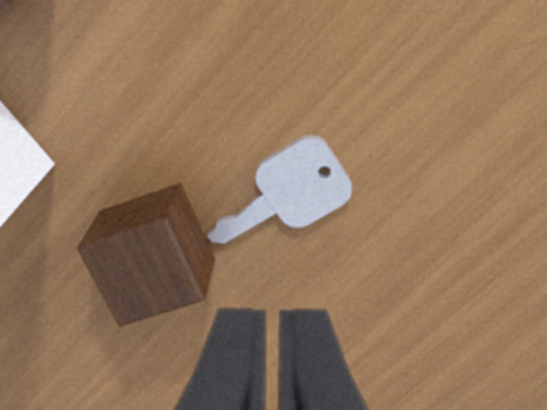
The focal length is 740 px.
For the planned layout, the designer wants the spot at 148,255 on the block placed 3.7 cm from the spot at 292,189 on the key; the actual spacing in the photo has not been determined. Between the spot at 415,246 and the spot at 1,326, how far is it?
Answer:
14.3 cm
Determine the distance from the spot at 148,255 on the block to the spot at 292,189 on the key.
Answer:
4.8 cm
